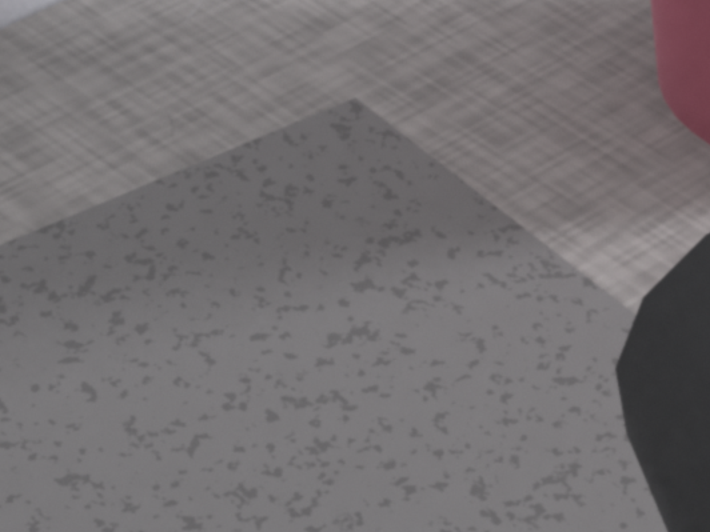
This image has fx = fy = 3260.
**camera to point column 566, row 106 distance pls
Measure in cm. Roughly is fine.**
90 cm

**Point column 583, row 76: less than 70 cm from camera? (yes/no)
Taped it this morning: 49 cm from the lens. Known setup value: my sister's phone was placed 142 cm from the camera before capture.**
yes

